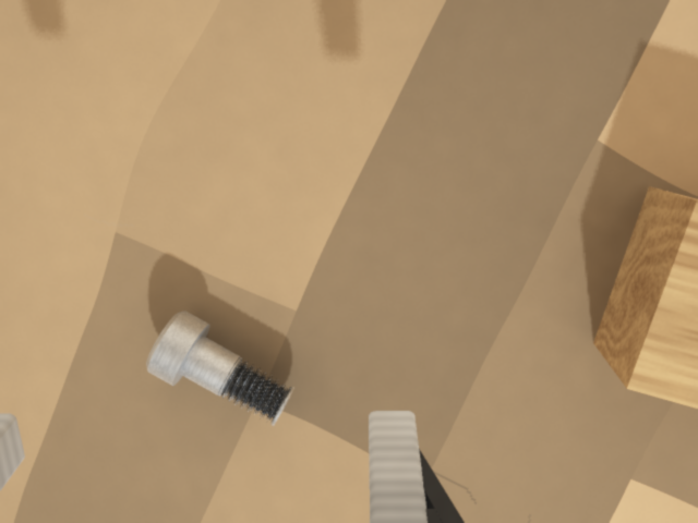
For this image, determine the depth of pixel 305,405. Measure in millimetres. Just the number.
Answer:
195
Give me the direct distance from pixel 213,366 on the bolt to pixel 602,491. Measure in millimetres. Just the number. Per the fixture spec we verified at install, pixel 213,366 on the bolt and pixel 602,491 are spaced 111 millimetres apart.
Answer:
111
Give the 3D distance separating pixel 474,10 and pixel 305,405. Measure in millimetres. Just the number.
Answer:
113
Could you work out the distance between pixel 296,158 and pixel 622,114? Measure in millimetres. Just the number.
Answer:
82
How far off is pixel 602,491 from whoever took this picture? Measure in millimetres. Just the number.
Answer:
191
